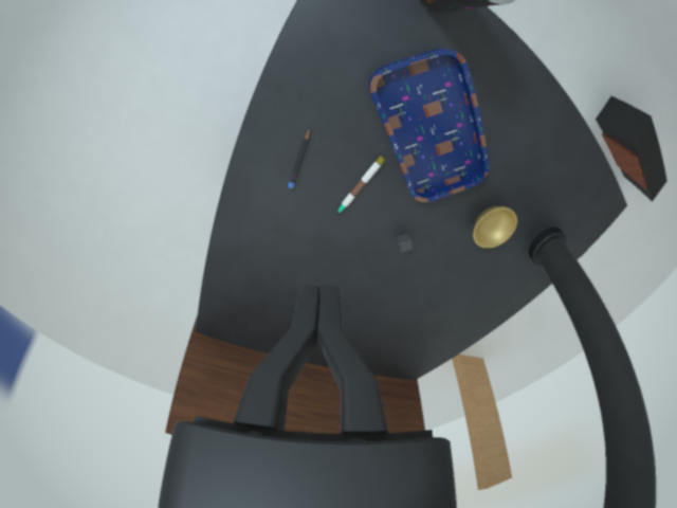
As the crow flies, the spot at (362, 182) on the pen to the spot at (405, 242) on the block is 122 millimetres.
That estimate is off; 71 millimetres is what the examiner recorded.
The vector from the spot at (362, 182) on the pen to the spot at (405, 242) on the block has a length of 71 millimetres.
